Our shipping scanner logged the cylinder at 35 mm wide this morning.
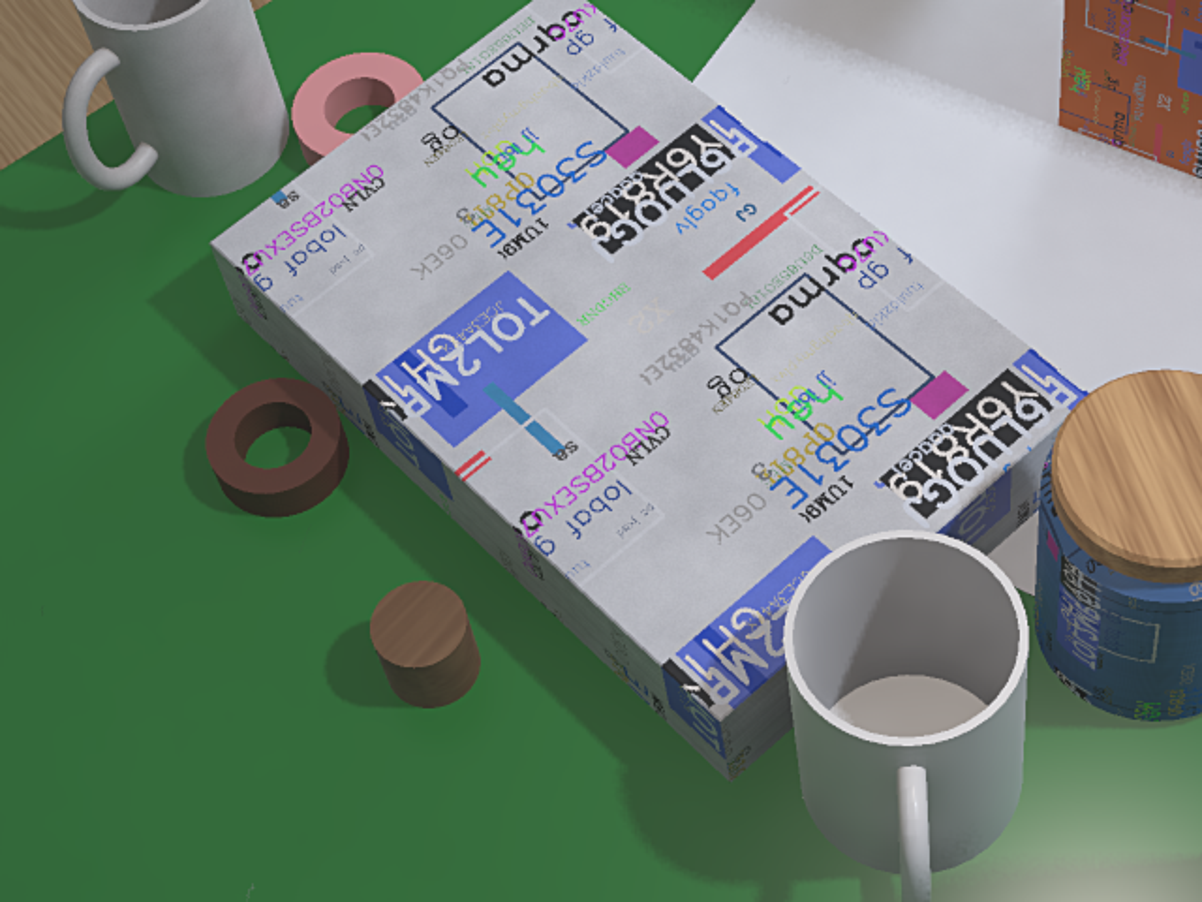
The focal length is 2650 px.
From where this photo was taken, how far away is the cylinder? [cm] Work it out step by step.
Actual size: about 3.5 cm (from the question)
Opposite edges: (380, 659), (469, 630)
Size in pixels = sqrt((469 - 380)^2 + (659 - 630)^2) = 94 px
Distance from the camera = focal length * actual size / size in pixels = 2650 * 3.5 / 94 = 98.7 cm
